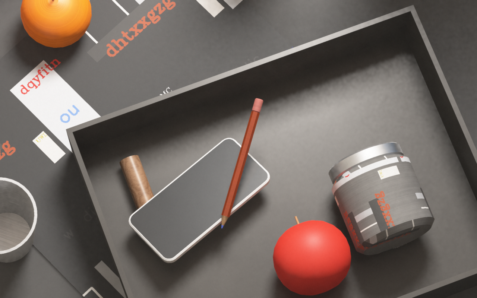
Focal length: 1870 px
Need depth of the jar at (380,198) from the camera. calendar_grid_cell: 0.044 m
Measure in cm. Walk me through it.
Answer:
True size: about 8.9 cm
Opposite edges: (341, 214), (418, 181)
Size in pixels = sqrt((418 - 341)^2 + (214 - 181)^2) = 84 px
Depth = focal length * true size / size in pixels = 1870 * 8.9 / 84 = 198.1 cm
